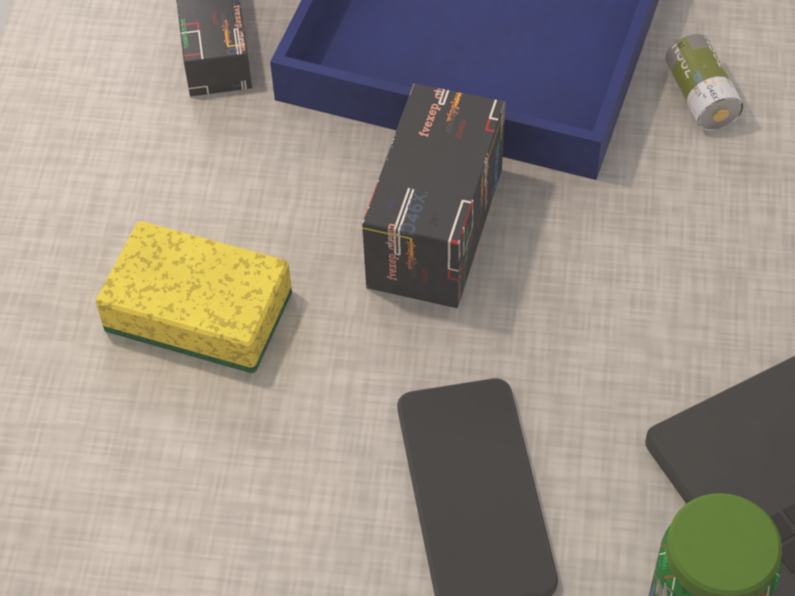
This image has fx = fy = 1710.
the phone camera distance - 101 centimetres.
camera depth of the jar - 88 centimetres.
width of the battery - 3 centimetres.
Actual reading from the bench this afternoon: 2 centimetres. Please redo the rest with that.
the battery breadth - 2 centimetres.
